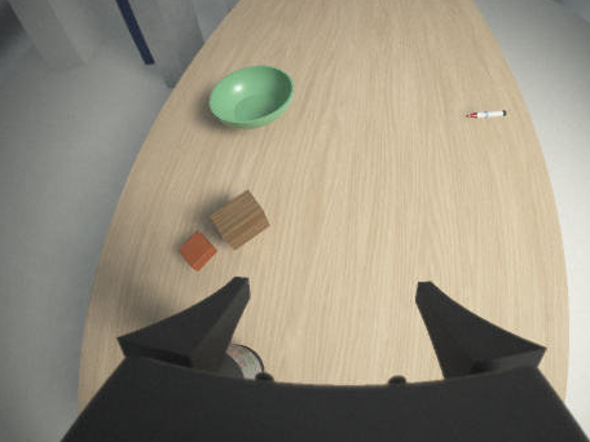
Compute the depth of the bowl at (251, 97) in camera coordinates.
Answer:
39.3 cm.
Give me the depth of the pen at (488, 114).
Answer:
35.1 cm.
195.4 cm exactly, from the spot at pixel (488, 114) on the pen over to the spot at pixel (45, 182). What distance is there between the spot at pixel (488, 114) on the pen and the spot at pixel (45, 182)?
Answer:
195.4 cm.
